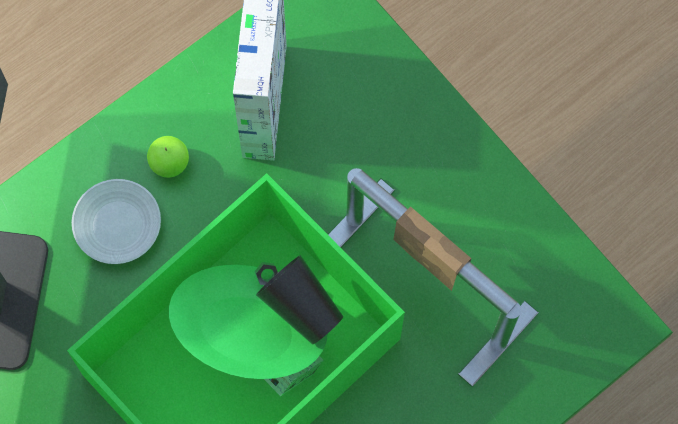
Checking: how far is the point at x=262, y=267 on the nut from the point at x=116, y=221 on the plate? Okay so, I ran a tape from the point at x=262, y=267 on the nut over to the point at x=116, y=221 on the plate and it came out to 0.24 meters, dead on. 0.24 meters
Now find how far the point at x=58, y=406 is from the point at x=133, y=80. ~1.13 meters
